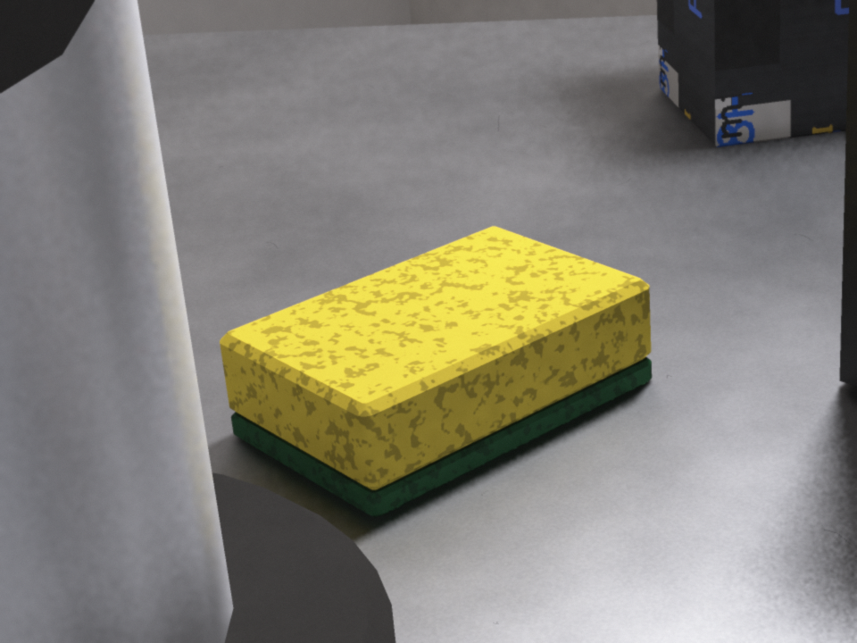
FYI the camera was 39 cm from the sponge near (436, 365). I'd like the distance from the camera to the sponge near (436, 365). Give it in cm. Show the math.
Depth ≈ 39.0 cm (as stated)
No estimate is needed, so the answer is 39.0 cm.
